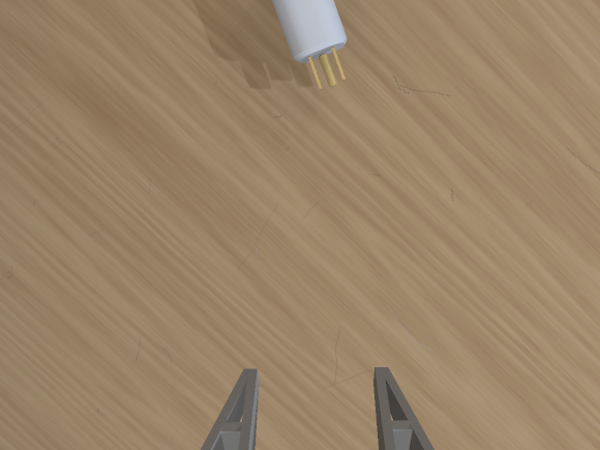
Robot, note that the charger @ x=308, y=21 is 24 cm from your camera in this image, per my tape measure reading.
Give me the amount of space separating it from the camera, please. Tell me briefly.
From what you told me, 24 cm.
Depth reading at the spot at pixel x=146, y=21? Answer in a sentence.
The camera is 27.2 cm from the spot at pixel x=146, y=21.
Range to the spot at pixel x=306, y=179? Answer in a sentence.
It's 27.8 cm away.
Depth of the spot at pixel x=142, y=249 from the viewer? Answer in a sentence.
That's 29.2 cm.
